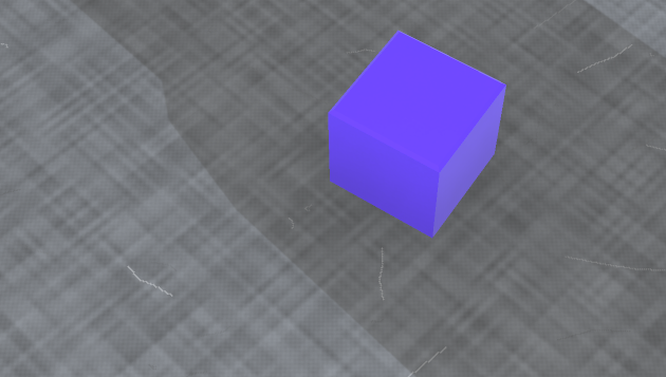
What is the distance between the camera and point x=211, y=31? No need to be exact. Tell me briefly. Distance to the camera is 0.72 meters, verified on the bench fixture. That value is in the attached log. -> Relative to the camera, point x=211, y=31 sits at a depth of 0.72 meters.
